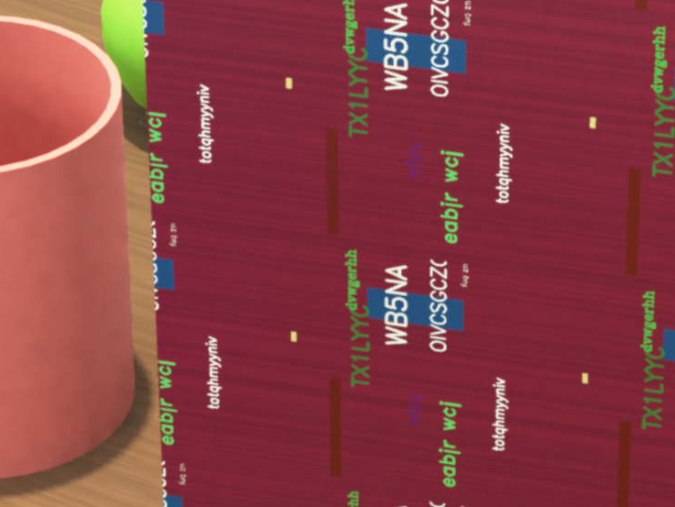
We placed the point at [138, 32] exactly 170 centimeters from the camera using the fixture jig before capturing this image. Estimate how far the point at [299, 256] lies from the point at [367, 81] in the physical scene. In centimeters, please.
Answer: 7.4 centimeters
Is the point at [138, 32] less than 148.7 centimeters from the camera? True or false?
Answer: false
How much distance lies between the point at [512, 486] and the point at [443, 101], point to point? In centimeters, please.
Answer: 14.9 centimeters
